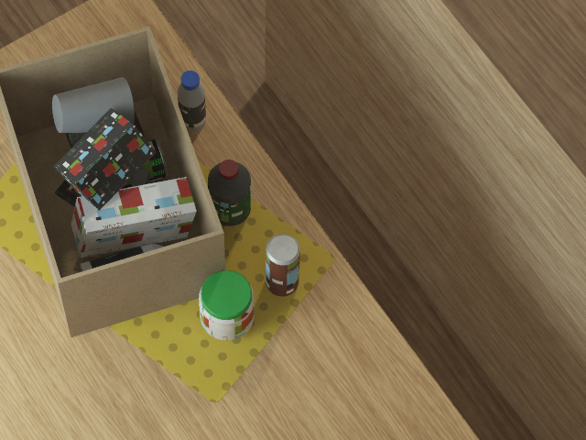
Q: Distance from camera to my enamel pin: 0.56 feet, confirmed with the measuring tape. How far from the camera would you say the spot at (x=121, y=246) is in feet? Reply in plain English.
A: The depth is 9.9 feet.
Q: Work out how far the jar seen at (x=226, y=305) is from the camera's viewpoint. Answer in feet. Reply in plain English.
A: Close to 9.7 feet.
